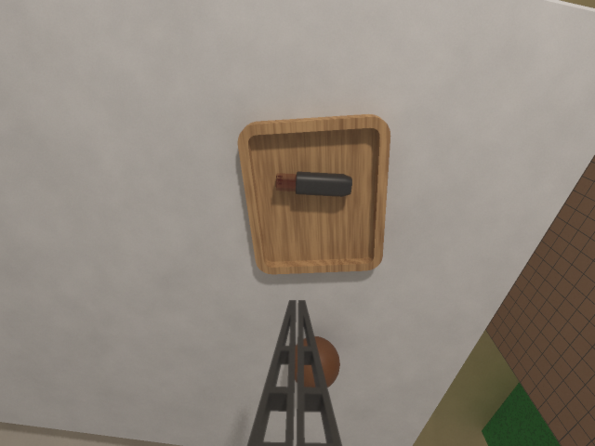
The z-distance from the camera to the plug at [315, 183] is 24 centimeters.
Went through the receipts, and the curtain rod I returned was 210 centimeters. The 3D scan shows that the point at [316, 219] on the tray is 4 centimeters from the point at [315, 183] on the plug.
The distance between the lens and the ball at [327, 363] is 30 centimeters.
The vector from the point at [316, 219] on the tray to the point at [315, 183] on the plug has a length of 4 centimeters.
